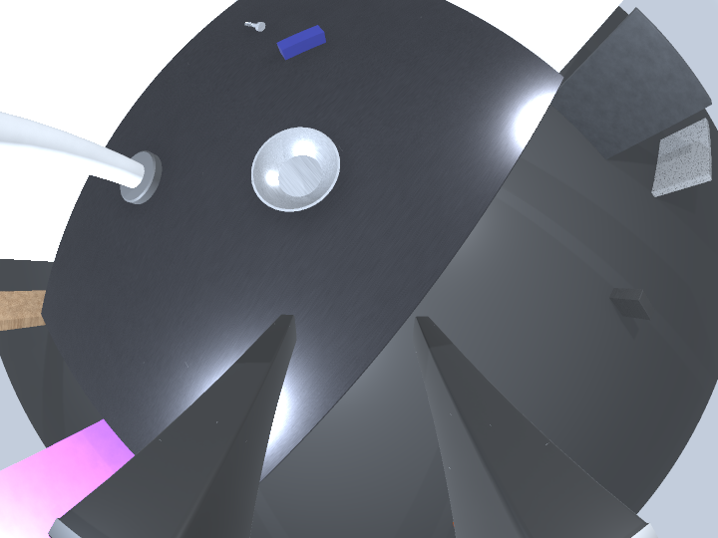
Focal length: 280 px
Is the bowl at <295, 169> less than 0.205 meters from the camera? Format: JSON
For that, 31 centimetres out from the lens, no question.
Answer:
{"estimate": false}
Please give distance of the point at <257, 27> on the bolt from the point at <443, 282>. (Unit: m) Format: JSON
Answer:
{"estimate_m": 1.079}
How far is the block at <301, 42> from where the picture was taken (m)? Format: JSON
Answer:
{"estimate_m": 0.298}
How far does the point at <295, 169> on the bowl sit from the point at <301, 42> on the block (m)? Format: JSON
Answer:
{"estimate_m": 0.201}
